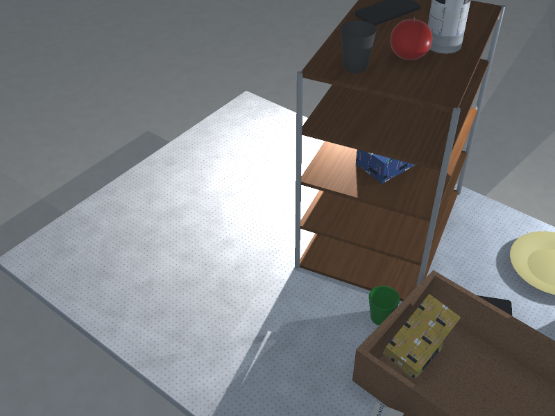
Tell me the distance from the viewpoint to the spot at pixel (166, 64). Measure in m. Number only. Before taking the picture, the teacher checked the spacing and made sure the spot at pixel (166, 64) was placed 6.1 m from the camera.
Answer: 6.1
